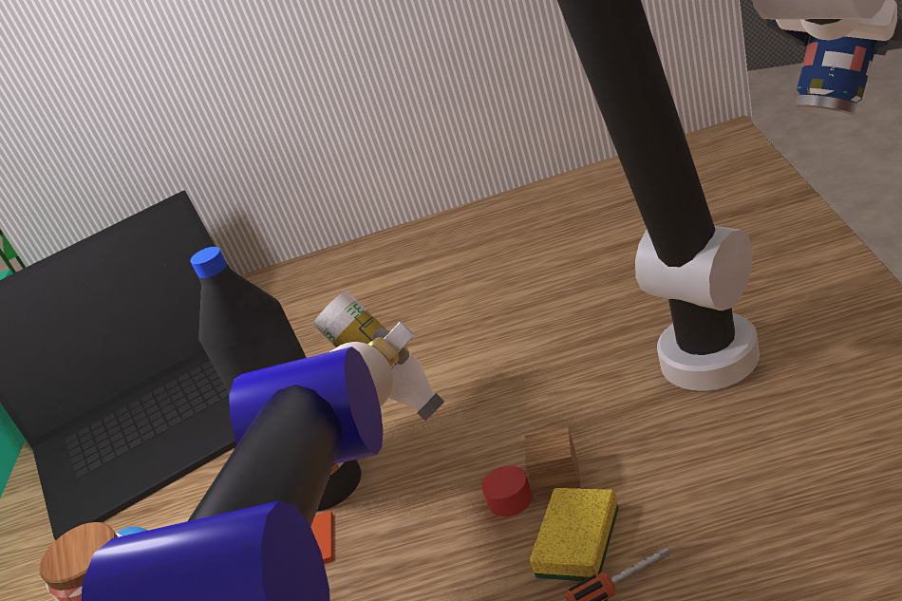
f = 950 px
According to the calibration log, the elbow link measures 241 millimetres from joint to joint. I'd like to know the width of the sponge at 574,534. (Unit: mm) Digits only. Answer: 68
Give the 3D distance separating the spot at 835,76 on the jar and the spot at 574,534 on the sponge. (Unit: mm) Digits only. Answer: 605
